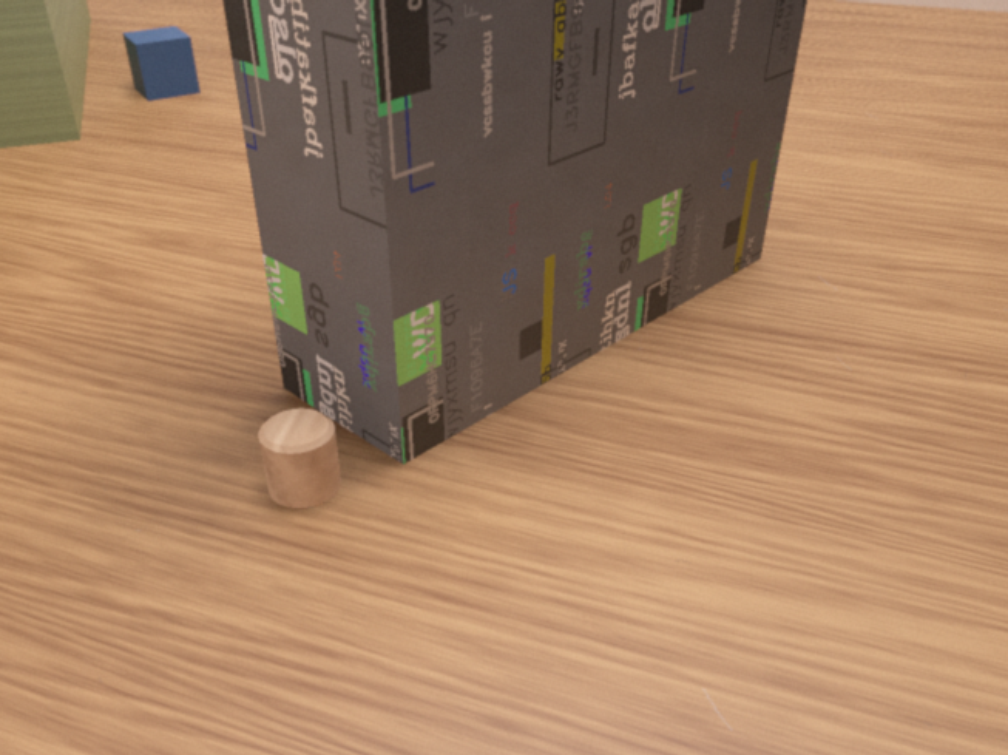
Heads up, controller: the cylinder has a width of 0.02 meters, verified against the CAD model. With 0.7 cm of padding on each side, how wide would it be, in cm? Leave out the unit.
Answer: 3.4
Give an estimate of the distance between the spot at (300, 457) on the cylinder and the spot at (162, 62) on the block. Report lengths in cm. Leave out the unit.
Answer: 41.8
